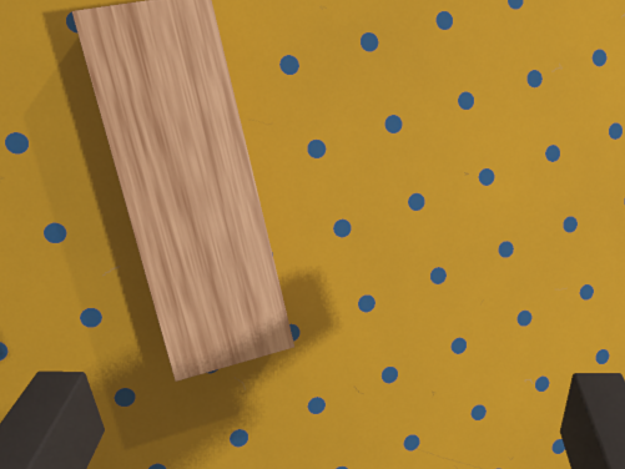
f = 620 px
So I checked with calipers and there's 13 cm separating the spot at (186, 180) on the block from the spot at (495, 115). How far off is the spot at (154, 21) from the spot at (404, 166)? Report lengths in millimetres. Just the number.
107

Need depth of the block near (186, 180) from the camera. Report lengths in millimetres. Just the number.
214

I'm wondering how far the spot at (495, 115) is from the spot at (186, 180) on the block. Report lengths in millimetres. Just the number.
130

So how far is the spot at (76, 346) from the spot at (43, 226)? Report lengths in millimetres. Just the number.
45

